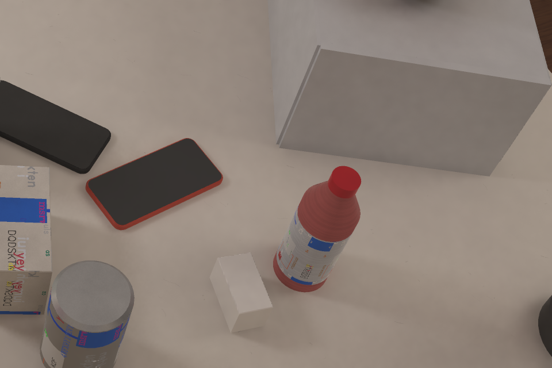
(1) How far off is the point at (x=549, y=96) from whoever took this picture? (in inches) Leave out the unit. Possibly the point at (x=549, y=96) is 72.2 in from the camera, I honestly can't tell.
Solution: 57.8
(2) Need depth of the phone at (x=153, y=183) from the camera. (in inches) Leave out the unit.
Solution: 47.1
